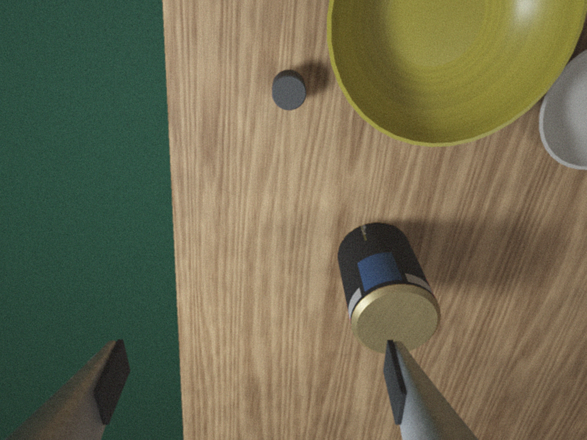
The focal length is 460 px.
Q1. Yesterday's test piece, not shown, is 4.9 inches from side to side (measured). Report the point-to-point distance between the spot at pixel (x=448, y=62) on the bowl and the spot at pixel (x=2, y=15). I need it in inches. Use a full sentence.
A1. Between the spot at pixel (x=448, y=62) on the bowl and the spot at pixel (x=2, y=15), the distance is 45.9 inches.

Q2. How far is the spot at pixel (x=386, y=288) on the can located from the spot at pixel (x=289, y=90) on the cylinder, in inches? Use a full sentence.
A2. Going straight from the spot at pixel (x=386, y=288) on the can to the spot at pixel (x=289, y=90) on the cylinder covers 6.9 inches.

